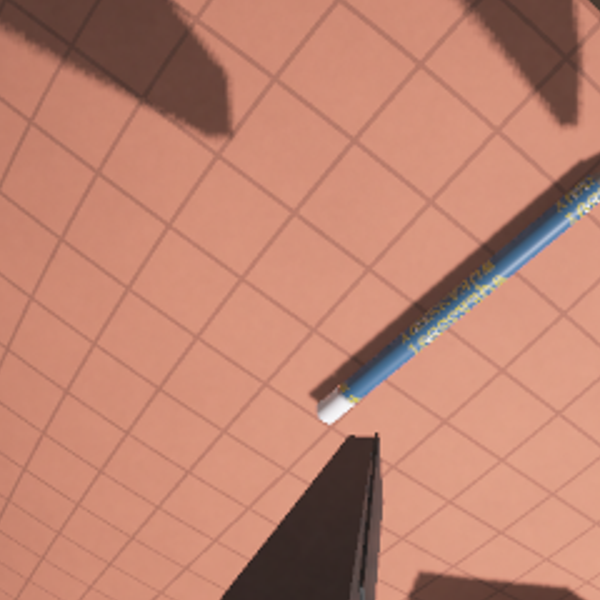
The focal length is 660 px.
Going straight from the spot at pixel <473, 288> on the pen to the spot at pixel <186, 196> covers 0.08 metres.
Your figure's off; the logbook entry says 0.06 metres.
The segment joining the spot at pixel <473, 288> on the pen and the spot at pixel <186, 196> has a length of 0.06 metres.
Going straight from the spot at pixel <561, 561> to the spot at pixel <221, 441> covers 0.1 metres.
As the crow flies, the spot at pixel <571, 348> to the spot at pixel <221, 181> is 0.08 metres.
